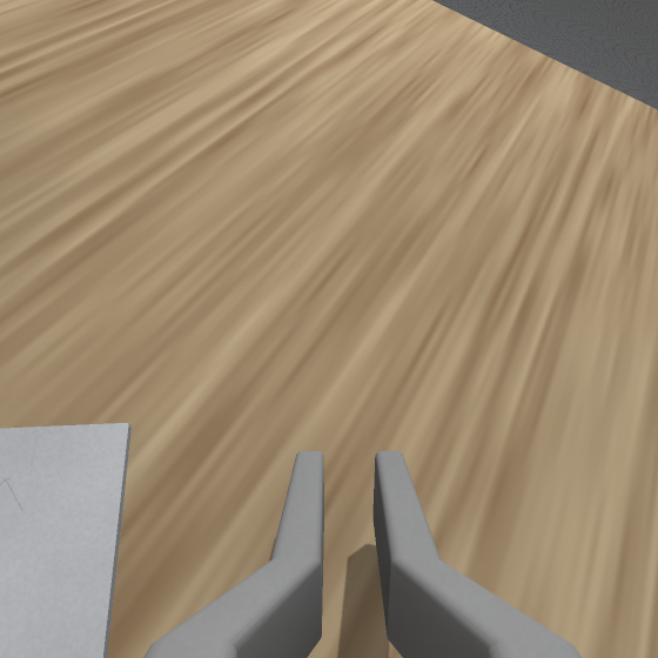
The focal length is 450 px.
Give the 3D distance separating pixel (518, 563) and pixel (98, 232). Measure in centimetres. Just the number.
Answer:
13.6
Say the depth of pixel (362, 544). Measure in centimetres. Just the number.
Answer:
9.7
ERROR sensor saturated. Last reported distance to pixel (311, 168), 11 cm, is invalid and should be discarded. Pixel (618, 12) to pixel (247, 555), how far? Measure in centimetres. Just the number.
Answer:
292.9
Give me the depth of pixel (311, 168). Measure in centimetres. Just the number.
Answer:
15.9
